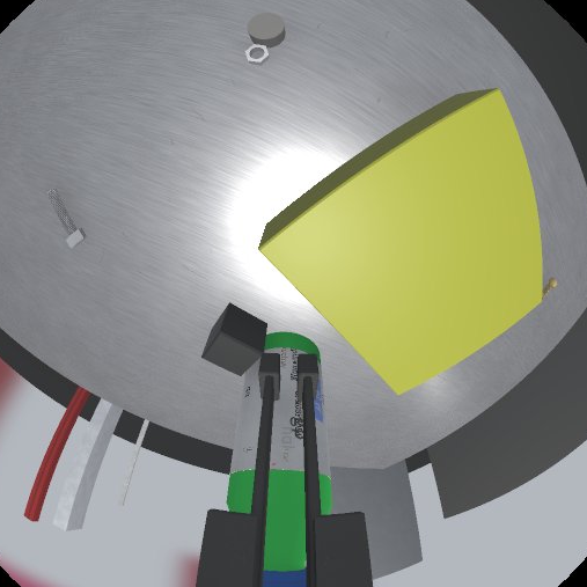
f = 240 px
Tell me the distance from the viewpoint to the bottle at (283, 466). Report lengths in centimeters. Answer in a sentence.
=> It's 8.9 cm away.
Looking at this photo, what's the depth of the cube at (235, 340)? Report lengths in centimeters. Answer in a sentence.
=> I'd estimate 13.1 cm.
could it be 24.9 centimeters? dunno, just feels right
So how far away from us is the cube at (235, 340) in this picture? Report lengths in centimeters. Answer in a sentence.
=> I'd estimate 13.1 cm.
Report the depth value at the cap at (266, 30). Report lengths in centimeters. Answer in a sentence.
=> It's about 6 cm away.
